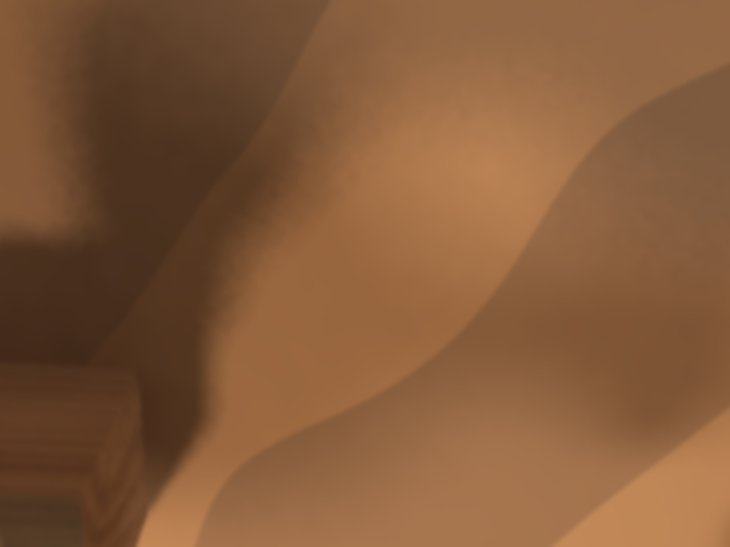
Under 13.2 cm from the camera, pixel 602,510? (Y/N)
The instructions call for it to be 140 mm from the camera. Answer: N.
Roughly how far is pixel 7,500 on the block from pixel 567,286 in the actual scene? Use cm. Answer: 9.6
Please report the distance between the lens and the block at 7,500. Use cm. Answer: 12.2
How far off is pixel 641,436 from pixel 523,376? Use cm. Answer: 2.8
